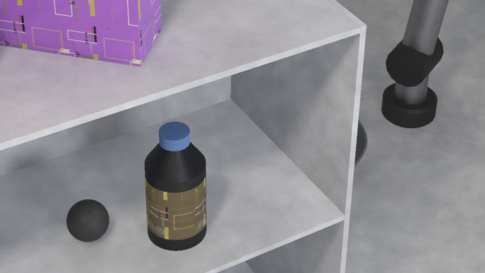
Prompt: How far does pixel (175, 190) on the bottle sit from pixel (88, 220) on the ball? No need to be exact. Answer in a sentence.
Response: They're about 10 cm apart.

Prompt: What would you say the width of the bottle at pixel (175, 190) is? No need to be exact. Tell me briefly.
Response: 6 cm

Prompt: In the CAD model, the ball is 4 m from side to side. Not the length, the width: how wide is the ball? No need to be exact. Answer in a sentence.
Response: About 4 cm, going by the photo. Is 4 m a typo?

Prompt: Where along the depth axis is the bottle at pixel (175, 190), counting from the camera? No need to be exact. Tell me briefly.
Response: 111 cm or so.

